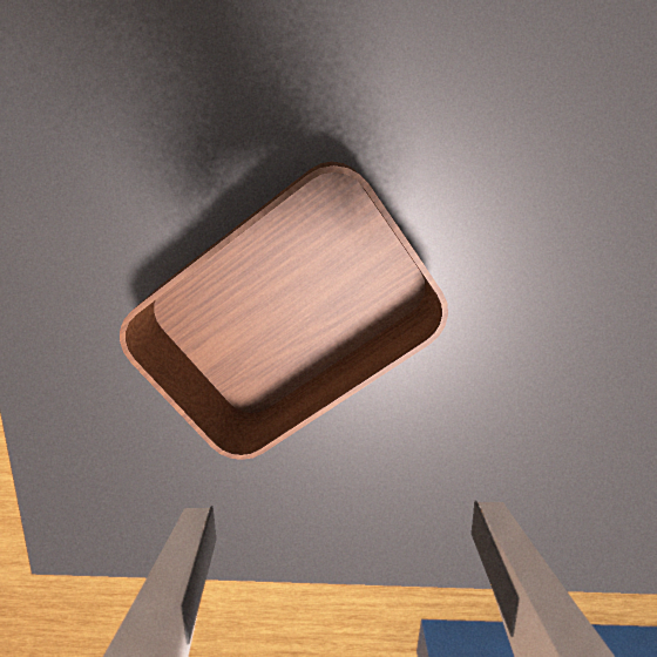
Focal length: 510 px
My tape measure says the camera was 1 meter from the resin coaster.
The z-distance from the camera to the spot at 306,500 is 0.396 meters.
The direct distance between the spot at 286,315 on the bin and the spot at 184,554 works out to 0.227 meters.
